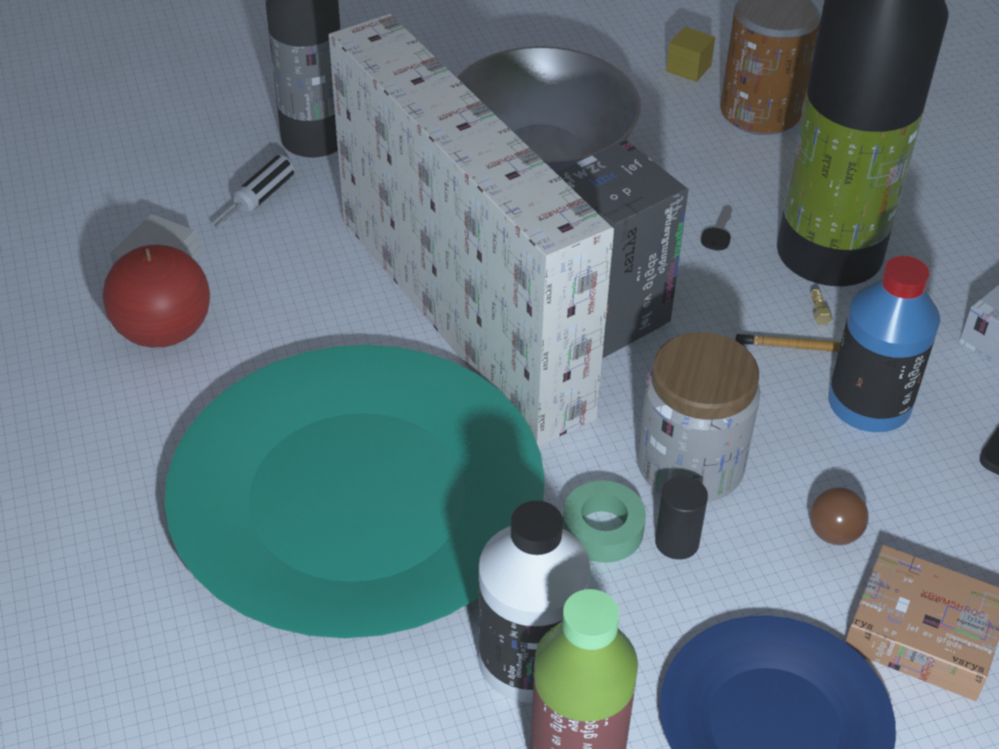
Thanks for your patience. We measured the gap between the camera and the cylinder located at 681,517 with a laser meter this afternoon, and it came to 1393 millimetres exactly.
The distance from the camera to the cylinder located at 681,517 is 1393 millimetres.
